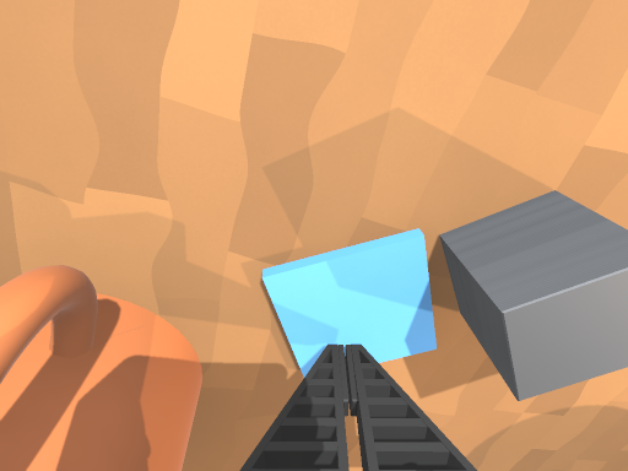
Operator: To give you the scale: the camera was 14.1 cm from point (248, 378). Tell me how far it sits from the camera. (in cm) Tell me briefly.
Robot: No need to estimate: it's 14.1 cm.
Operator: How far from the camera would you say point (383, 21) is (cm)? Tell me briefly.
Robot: The depth is 8.3 cm.
